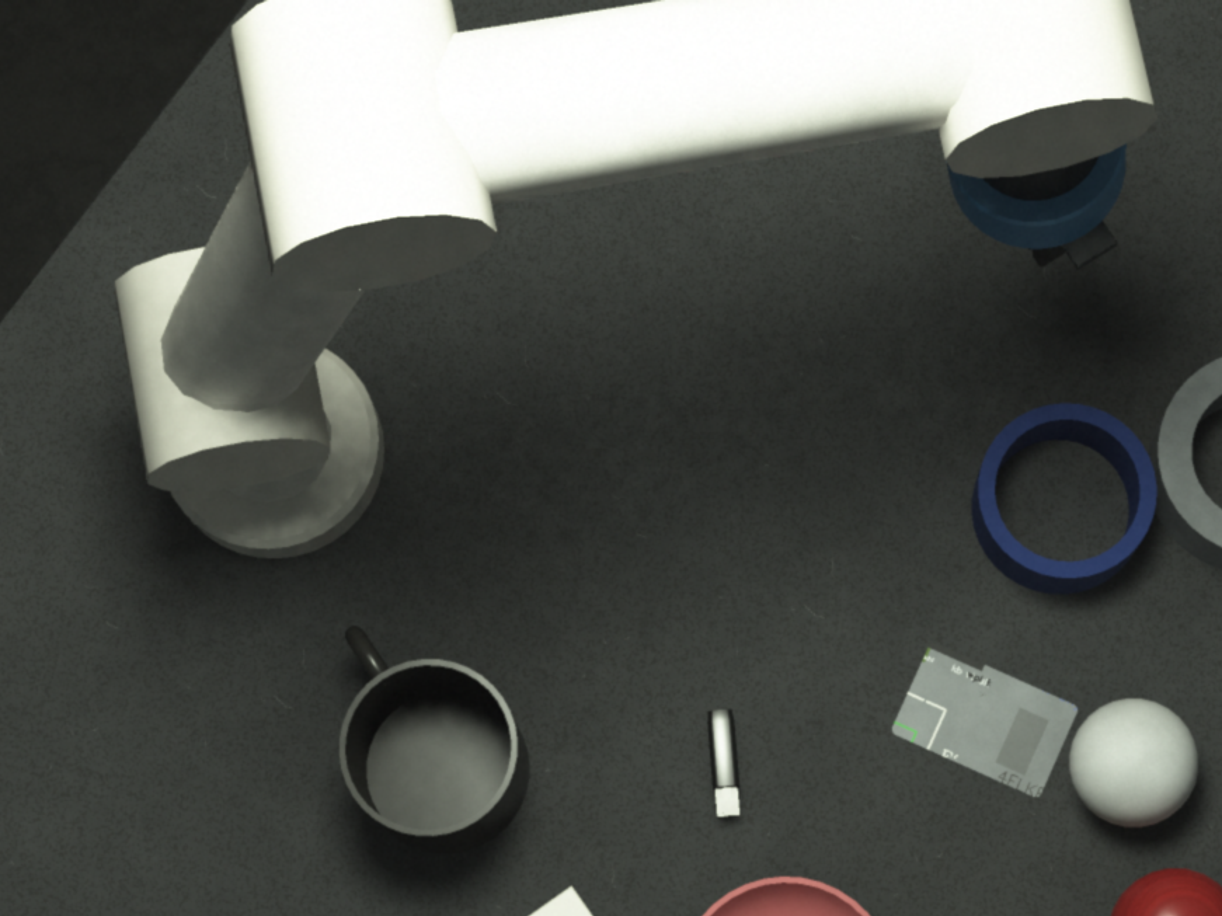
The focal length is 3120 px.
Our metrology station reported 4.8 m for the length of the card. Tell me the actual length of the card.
4.8 m can't be right. It looks like about 0.09 m.

